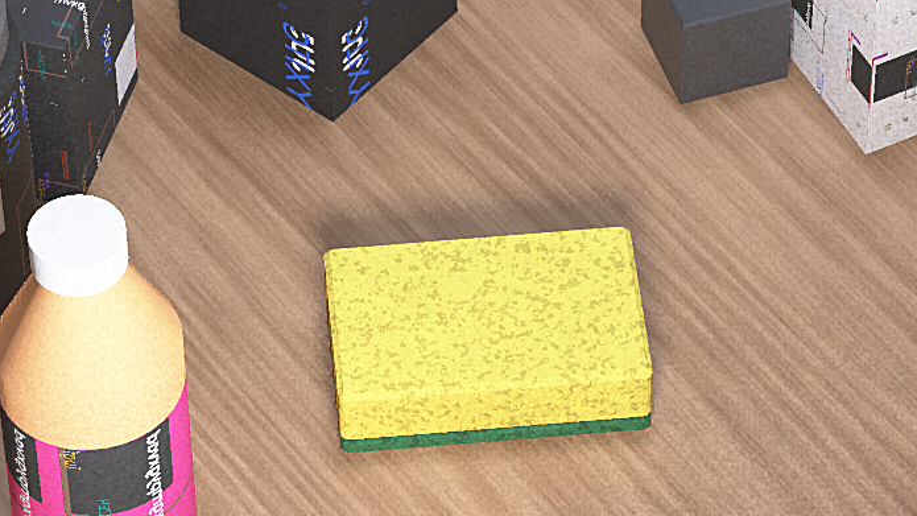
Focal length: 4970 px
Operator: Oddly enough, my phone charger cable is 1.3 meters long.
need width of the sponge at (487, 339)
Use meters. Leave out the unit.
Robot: 0.07
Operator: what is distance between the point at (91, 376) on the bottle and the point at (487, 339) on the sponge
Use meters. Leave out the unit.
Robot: 0.18
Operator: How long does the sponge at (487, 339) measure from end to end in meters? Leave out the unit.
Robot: 0.1
